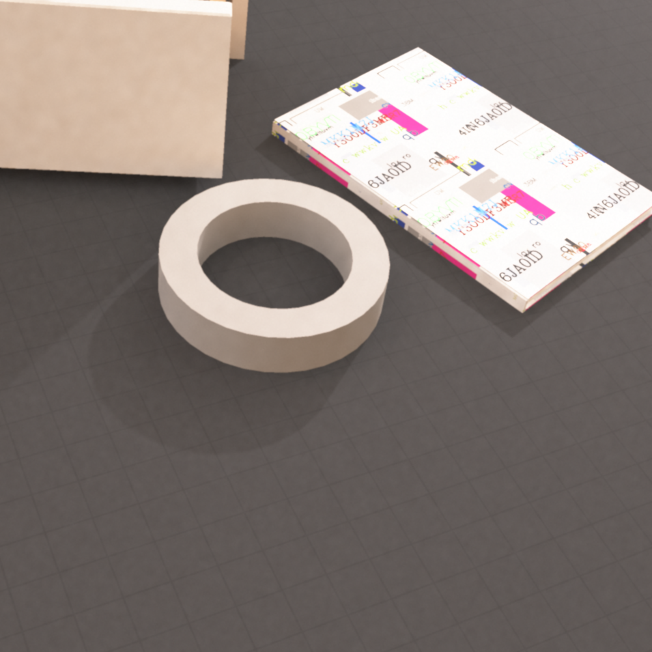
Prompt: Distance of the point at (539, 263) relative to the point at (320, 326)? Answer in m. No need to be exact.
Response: They're about 0.14 metres apart.

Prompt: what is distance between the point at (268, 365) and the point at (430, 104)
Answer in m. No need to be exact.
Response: approx 0.23 metres

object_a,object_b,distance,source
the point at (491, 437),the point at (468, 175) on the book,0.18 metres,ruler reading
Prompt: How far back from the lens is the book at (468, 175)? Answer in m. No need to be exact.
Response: It's 0.64 metres away.

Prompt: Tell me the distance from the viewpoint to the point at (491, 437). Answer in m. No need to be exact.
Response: The depth is 0.53 metres.

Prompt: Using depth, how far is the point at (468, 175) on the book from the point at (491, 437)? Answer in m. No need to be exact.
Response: No need to estimate: it's 0.18 metres.

